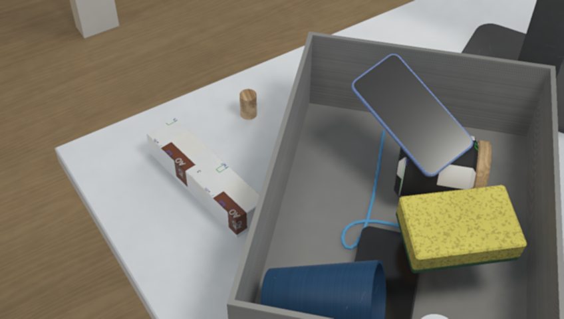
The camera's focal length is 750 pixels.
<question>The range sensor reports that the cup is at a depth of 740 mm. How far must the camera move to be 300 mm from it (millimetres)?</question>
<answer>440 mm.</answer>
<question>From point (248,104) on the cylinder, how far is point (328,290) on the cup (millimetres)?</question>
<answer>335 mm.</answer>
